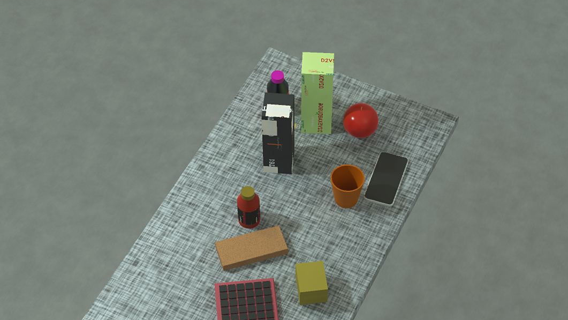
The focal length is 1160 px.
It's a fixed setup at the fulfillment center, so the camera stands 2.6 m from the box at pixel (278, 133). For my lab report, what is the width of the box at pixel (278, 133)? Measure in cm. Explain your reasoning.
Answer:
Distance from the camera: about 260.0 cm (given)
Opposite edges: (262, 133), (294, 133)
Apparent size = 294 - 262 = 32 px
Actual size = distance from the camera * apparent size / focal length = 260.0 * 32 / 1160 = 7.2 cm
